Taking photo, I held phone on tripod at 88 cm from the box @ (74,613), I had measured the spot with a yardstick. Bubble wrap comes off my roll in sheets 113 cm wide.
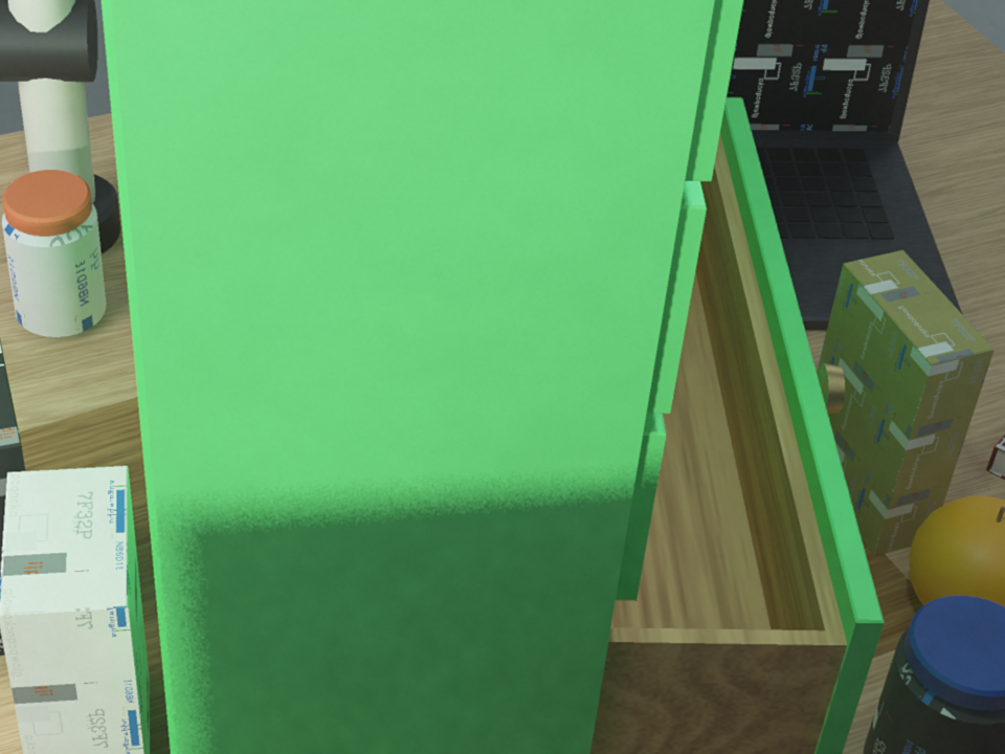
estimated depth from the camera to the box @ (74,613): 88 cm
